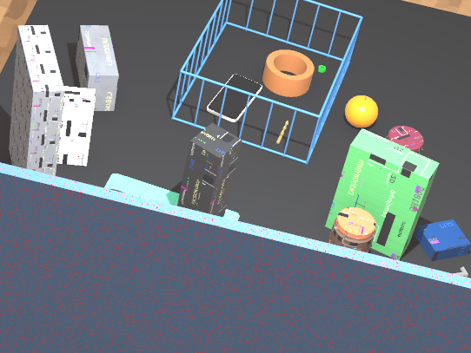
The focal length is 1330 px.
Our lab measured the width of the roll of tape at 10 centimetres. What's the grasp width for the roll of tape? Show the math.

Physical size = 10.0 cm (given)
No estimate is needed, so the answer is 10.0 cm.
